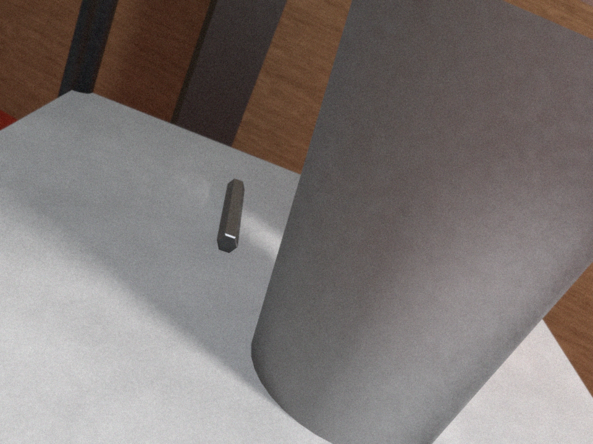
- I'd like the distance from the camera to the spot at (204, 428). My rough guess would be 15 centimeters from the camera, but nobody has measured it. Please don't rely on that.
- Looks like 13.9 centimeters.
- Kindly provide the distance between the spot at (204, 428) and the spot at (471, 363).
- The distance is about 6.1 centimeters.
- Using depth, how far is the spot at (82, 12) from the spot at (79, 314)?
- Around 18.3 centimeters, point to point.
